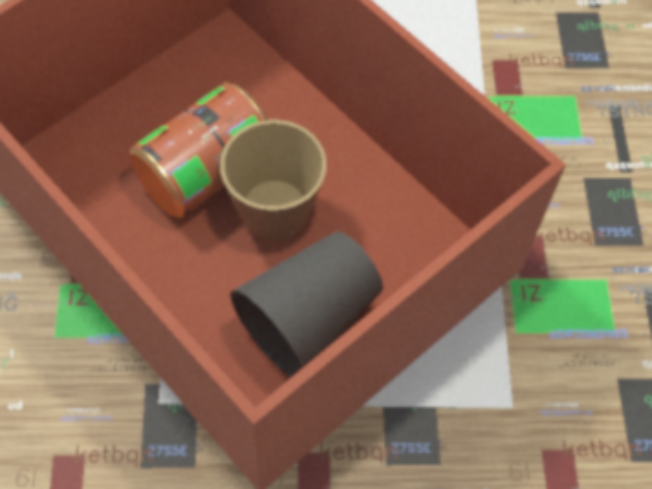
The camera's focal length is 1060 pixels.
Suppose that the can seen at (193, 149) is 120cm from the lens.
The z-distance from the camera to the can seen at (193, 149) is 120cm.
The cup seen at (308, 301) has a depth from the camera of 110cm.
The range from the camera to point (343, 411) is 112cm.
